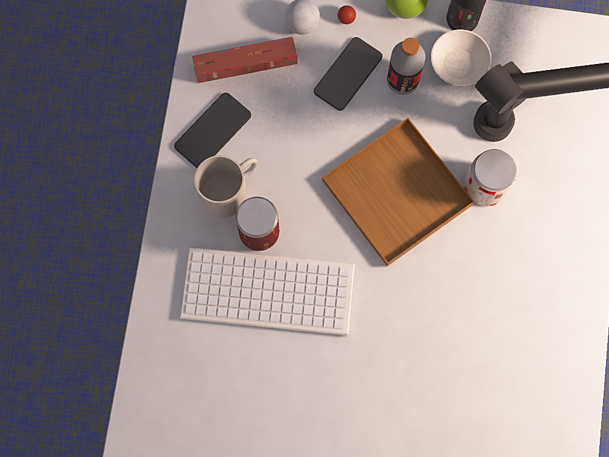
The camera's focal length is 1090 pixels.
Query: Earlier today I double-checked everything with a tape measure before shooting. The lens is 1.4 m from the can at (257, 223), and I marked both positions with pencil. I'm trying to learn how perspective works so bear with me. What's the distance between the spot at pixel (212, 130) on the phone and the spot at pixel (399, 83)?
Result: Approx. 0.26 m.
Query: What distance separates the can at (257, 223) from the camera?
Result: 1.4 m.
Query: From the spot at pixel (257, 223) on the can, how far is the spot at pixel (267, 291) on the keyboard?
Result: Approx. 0.1 m.
